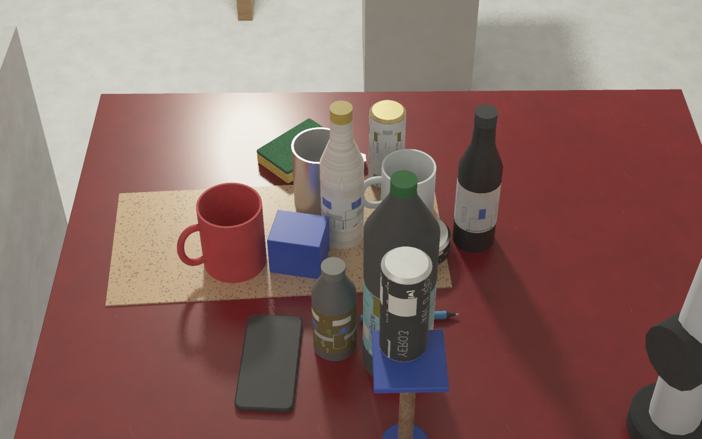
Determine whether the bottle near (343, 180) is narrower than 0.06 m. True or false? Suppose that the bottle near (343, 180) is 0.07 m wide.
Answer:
False
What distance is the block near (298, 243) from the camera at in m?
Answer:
1.74
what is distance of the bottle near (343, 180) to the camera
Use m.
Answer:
1.73
